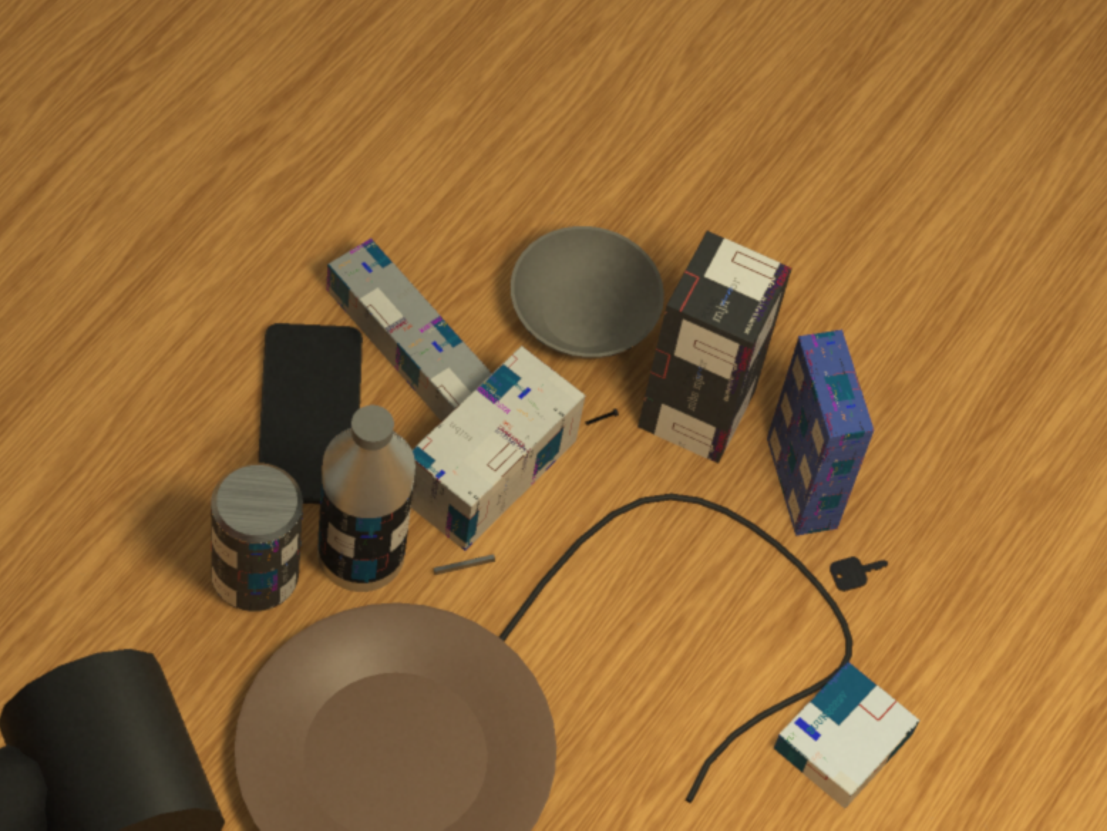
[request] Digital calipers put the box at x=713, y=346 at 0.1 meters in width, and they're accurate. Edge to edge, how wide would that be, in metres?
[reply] 0.1 meters
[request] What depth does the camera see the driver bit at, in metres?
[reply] approx. 2.79 meters
